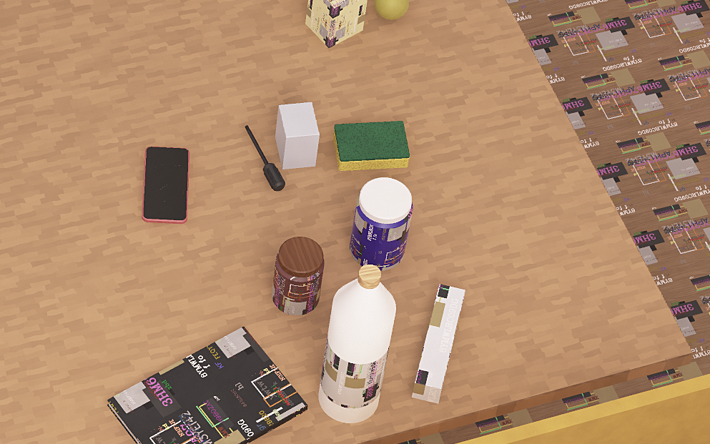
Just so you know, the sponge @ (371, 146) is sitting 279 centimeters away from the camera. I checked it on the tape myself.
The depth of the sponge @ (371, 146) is 279 centimeters.
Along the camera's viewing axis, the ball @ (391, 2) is 290 centimeters out.
